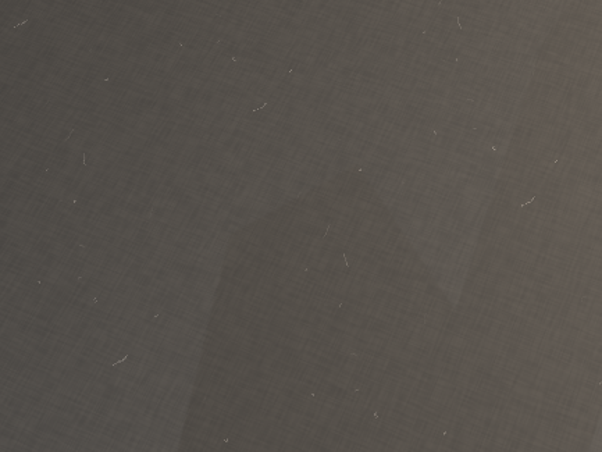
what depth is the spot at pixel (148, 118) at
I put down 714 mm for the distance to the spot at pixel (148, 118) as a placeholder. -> Roughly 533 mm.
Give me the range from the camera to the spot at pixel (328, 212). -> Roughly 493 mm.
